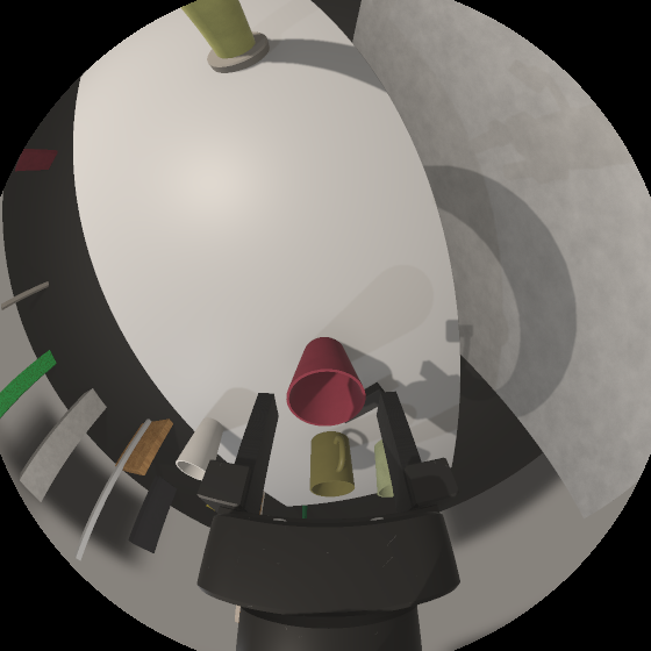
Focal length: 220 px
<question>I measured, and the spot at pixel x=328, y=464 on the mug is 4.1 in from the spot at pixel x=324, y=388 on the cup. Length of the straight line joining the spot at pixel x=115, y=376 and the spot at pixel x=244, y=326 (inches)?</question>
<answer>51.9 in.</answer>
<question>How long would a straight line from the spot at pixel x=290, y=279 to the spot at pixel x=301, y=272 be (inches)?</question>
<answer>0.5 in.</answer>
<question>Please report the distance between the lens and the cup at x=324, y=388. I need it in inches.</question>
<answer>8.1 in.</answer>
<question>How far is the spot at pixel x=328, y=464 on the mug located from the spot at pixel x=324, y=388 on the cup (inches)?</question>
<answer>4.1 in.</answer>
